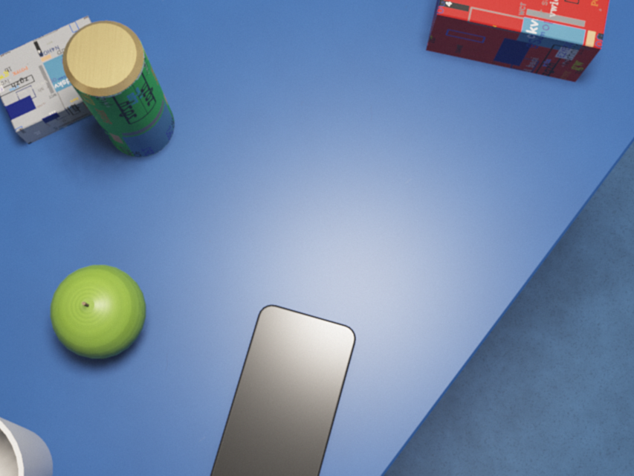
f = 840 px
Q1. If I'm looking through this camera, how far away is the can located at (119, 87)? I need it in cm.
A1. 53.7 centimeters

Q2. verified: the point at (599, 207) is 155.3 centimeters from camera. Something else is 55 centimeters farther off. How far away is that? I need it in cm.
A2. 210.3 centimeters

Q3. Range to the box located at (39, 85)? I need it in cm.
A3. 70.5 centimeters

